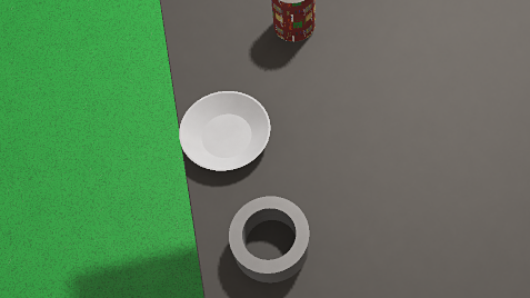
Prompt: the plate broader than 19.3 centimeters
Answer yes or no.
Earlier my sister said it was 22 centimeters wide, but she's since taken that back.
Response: no

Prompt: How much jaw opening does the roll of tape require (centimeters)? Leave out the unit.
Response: 11.2

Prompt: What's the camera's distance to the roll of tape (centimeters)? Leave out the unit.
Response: 87.7

